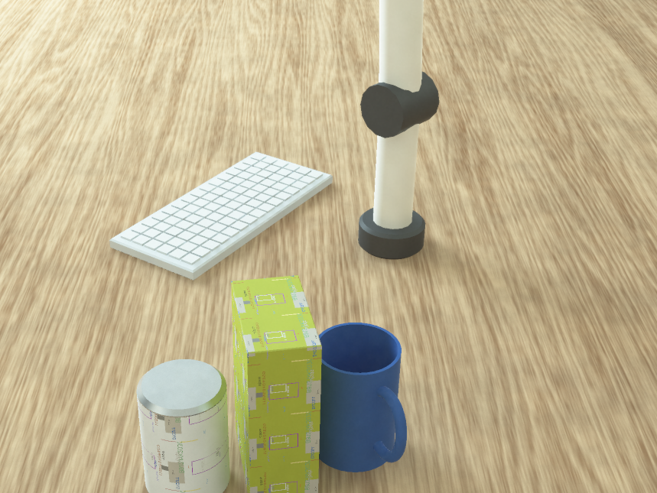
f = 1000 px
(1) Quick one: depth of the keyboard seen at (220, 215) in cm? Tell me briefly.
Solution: The depth of the keyboard seen at (220, 215) is 126.1 centimetres.
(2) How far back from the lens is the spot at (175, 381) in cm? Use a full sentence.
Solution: The camera sees the spot at (175, 381) at a depth of 82.8 centimetres.
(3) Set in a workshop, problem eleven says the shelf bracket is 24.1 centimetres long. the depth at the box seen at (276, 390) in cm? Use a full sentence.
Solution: The box seen at (276, 390) has a depth from the camera of 79.5 centimetres.
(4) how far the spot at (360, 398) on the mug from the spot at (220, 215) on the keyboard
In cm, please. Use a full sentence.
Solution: The distance from the spot at (360, 398) on the mug to the spot at (220, 215) on the keyboard is 47 centimetres.
